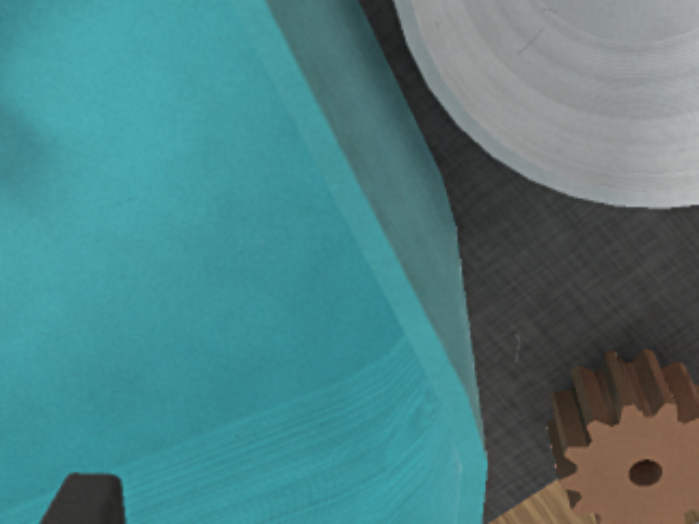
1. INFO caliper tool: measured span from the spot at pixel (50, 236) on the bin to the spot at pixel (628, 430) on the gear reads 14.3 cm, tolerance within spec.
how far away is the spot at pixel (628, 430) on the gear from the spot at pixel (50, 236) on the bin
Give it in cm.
14.3 cm
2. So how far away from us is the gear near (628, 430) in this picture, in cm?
The depth is 24.2 cm.
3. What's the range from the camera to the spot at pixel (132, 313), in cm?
The depth is 25.6 cm.
